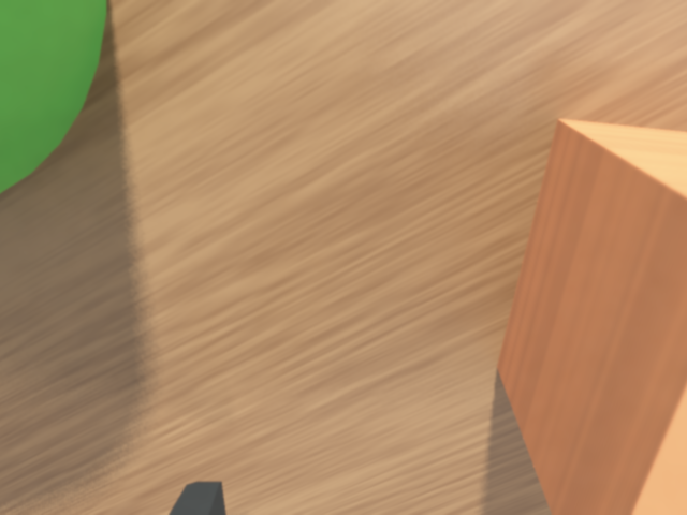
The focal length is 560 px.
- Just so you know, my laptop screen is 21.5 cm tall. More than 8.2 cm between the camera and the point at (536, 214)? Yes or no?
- yes
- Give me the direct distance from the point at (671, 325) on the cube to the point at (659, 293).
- 0.4 cm
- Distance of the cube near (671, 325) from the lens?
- 5.6 cm
